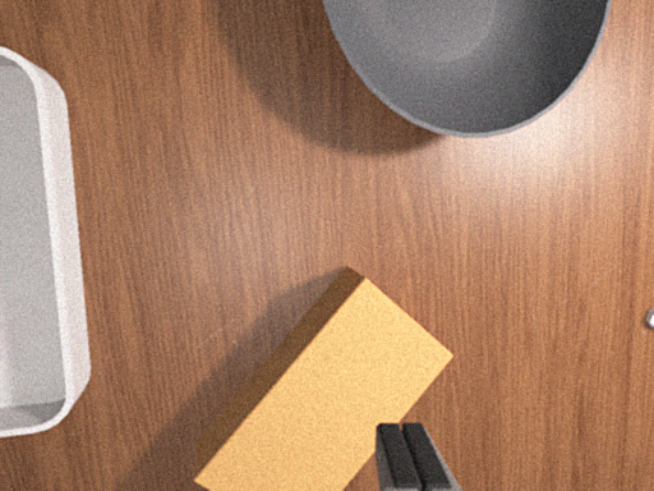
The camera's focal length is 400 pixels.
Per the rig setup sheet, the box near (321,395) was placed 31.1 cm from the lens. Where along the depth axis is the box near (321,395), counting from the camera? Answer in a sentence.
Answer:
It's 31.1 cm.
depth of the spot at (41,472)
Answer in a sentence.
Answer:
It's 31.9 cm away.
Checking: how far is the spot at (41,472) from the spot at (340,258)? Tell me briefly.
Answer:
Straight line: 29.2 cm.
